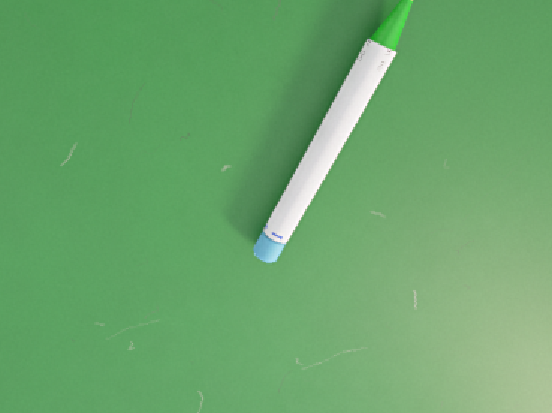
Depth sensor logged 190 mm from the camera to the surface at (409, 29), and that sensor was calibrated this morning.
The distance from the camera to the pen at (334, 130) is 192 mm.
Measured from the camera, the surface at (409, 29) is 190 mm away.
